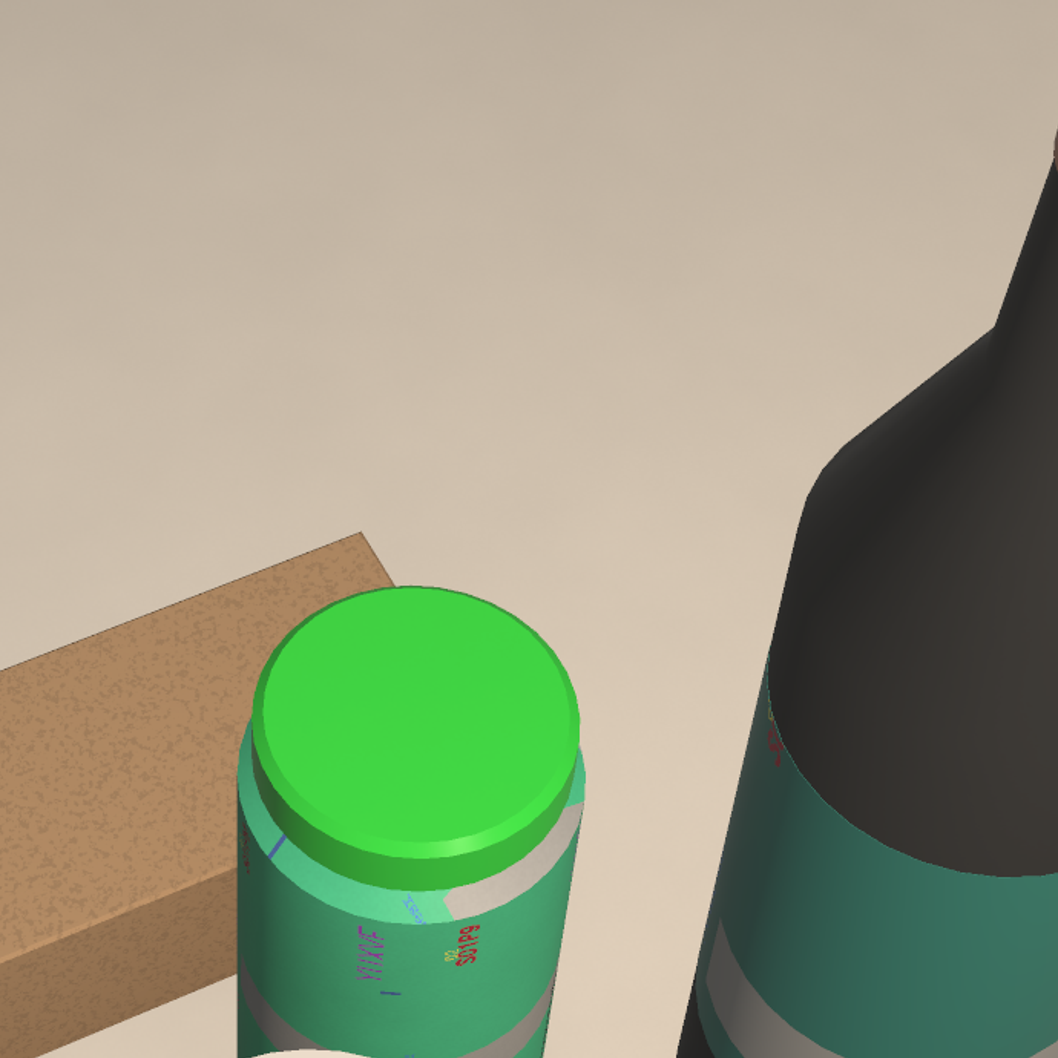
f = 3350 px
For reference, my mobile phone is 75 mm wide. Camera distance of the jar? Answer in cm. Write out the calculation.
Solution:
True size ≈ 6.1 cm
Opposite edges: (237, 839), (569, 893)
Apparent size = sqrt((569 - 237)^2 + (893 - 839)^2) = 336 px
Depth = focal length * true size / apparent size = 3350 * 6.1 / 336 = 60.8 cm
